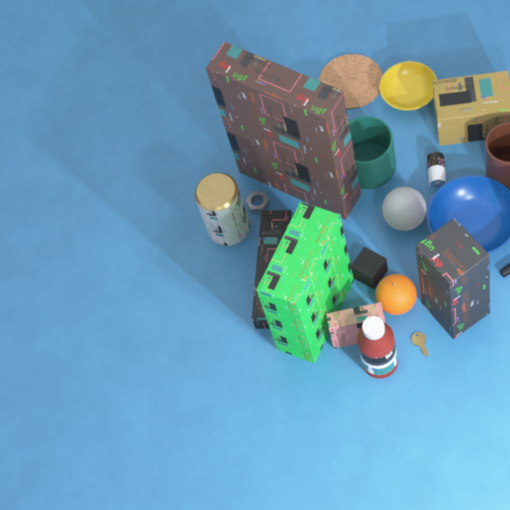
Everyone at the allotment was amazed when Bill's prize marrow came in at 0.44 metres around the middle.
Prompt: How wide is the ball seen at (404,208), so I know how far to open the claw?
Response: 0.06 metres.

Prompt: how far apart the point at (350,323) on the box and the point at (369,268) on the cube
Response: 0.11 metres.

